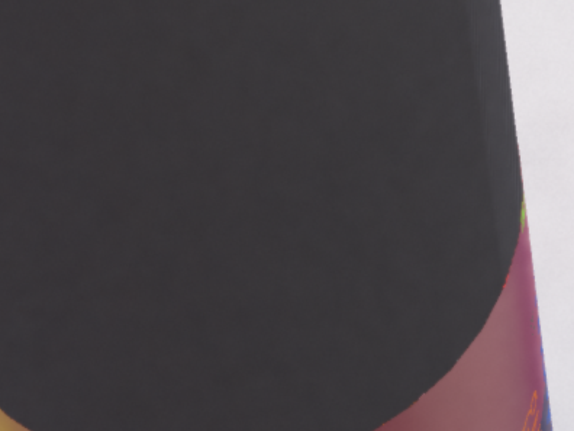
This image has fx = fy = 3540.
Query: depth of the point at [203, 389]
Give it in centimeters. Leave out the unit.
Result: 46.6
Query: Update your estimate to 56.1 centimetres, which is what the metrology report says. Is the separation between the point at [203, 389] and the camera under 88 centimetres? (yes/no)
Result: yes
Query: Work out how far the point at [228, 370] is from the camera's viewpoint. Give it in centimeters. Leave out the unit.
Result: 55.6
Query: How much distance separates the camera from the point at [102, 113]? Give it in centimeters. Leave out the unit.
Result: 50.1
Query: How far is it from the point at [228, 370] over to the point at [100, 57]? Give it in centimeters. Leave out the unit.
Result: 7.8
